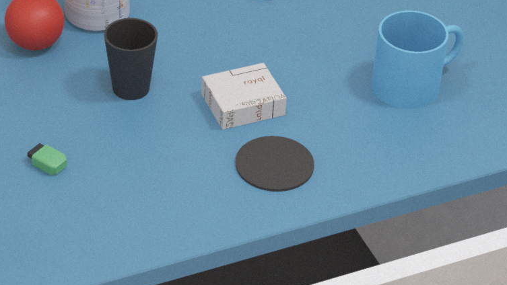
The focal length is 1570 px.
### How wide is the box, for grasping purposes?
roughly 0.09 meters

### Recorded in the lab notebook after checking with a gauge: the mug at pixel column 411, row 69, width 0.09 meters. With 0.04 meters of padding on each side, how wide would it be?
0.17 meters

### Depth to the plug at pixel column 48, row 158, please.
roughly 1.9 meters

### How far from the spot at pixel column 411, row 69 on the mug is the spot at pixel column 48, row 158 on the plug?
roughly 0.47 meters

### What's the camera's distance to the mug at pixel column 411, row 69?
roughly 1.97 meters

